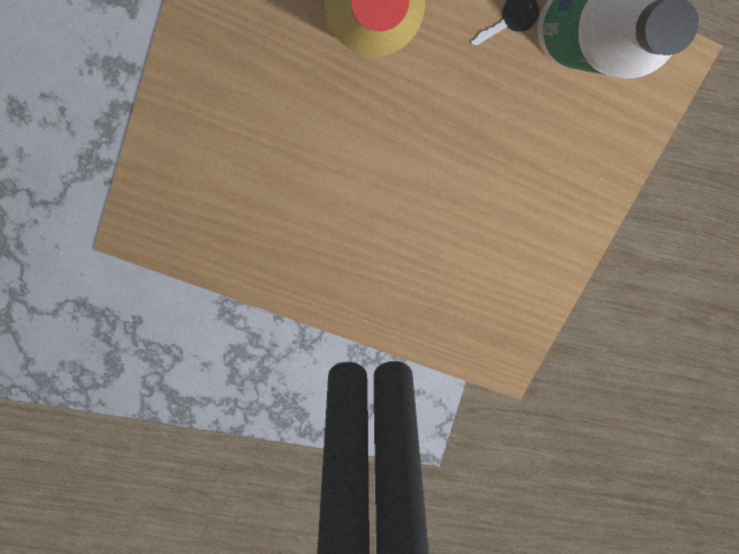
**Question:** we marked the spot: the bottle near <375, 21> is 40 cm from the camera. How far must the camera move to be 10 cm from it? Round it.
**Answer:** That comes to 30 cm.

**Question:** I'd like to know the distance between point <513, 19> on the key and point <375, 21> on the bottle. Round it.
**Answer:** I get 25 cm.

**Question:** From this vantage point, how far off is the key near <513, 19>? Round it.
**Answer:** That's 60 cm.

